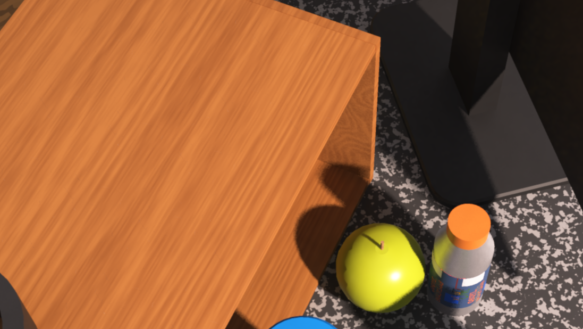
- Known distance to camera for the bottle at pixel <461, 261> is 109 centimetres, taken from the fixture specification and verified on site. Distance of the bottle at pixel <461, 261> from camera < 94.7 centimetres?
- no
